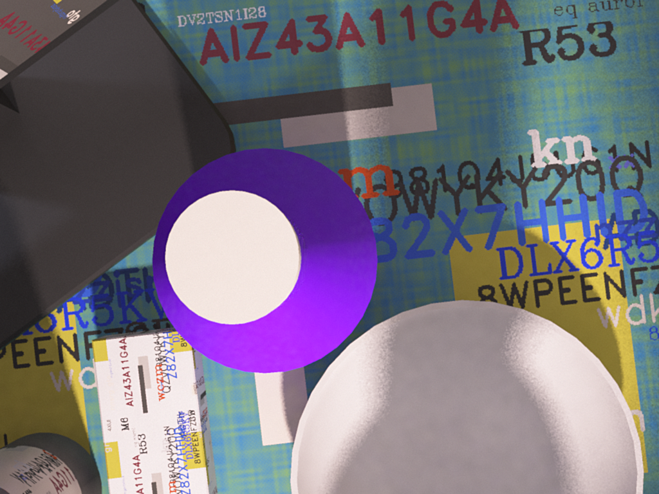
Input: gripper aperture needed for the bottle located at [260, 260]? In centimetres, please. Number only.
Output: 7.4
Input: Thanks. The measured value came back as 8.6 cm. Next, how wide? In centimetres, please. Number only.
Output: 8.6
